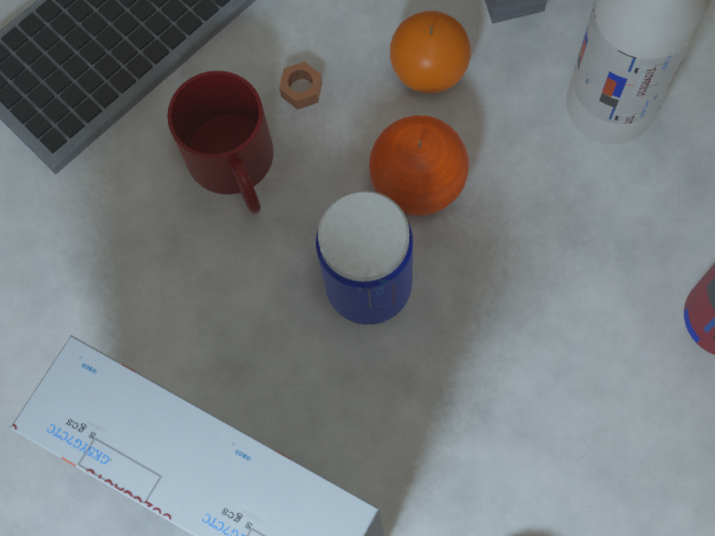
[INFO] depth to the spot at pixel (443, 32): 92.1 cm
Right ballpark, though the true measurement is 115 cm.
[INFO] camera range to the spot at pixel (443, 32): 115 cm
